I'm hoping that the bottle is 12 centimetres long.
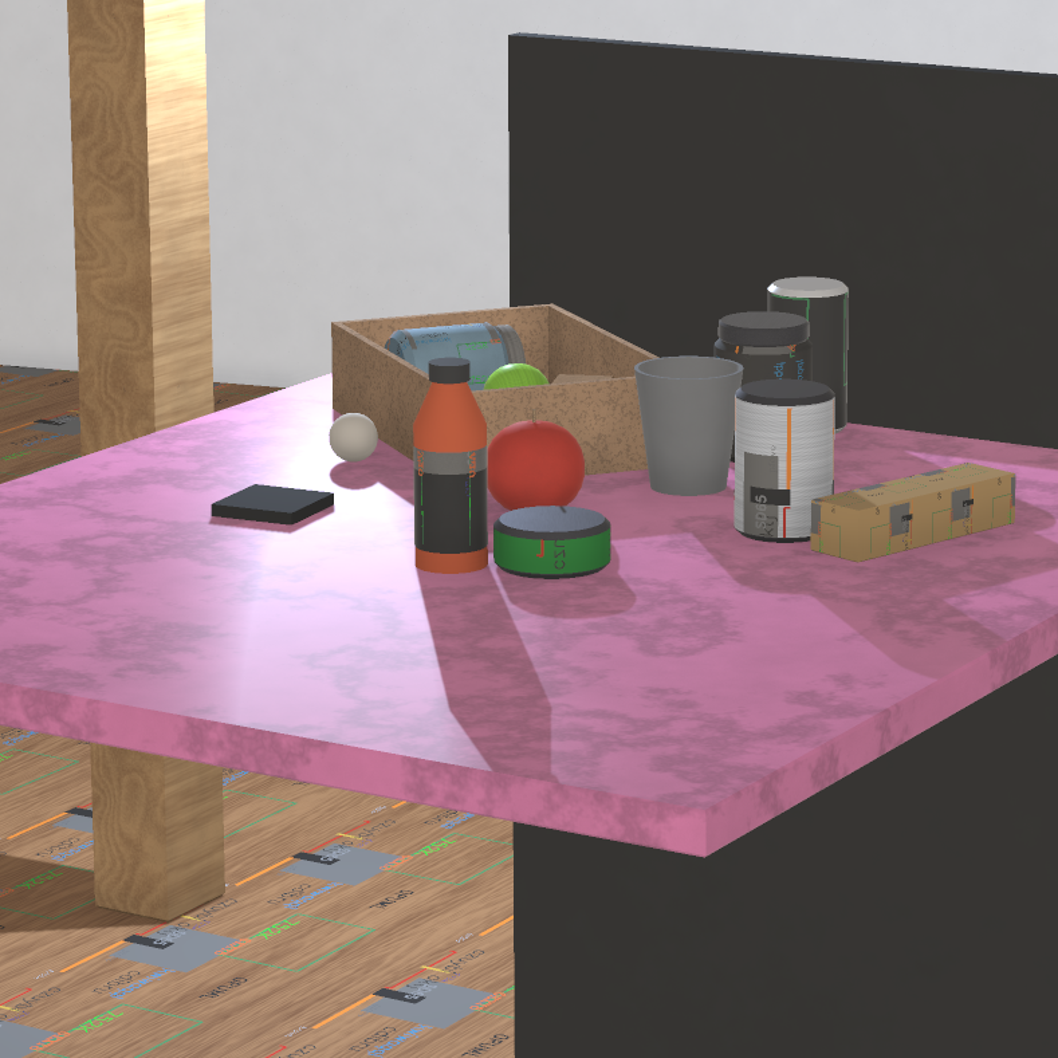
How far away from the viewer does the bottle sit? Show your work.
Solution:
True size ≈ 15.6 cm
Opposite edges: (448, 358), (451, 573)
Size in the image = √((451 − 448)² + (573 − 358)²) = 215 px
Focal length ≈ 4300 px
Distance = focal length × true size ÷ size in the image = 4300 × 15.6 ÷ 215 = 312.0 cm
